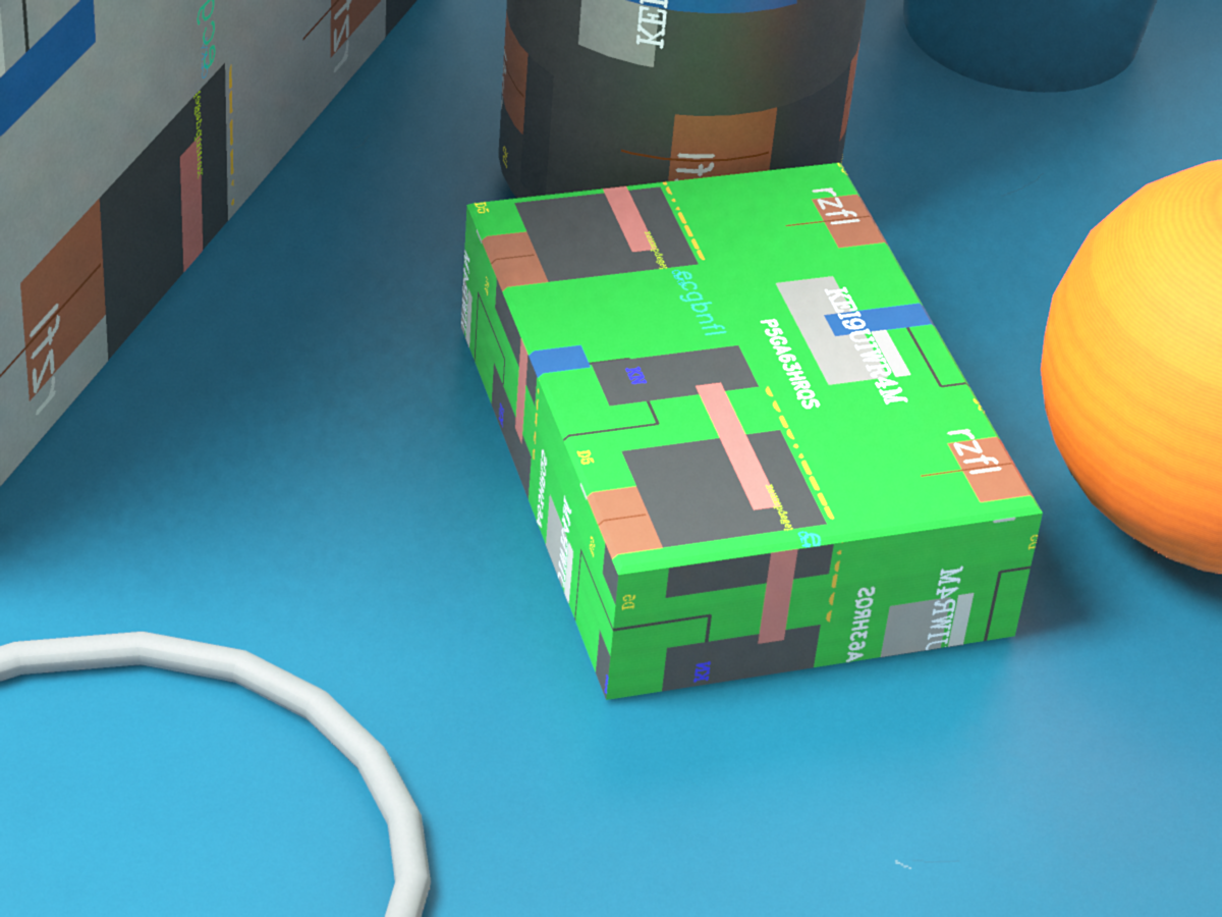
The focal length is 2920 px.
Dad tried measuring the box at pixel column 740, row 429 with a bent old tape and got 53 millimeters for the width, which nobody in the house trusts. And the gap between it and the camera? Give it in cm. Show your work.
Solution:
Physical size: about 7.4 cm
Endpoints: (511, 456), (967, 384)
Apparent size = sqrt((967 - 511)^2 + (456 - 384)^2) = 462 px
Distance = focal length * physical size / apparent size = 2920 * 7.4 / 462 = 46.8 cm
